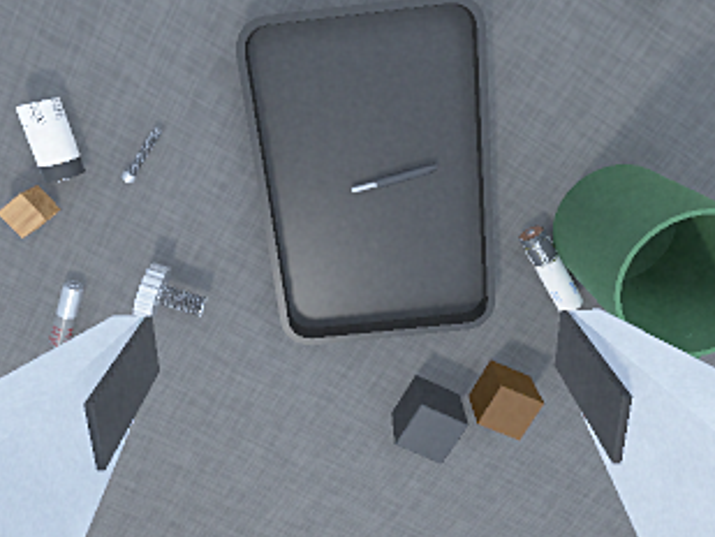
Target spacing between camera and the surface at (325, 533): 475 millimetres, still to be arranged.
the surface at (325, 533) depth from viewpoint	526 millimetres
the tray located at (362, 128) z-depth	389 millimetres
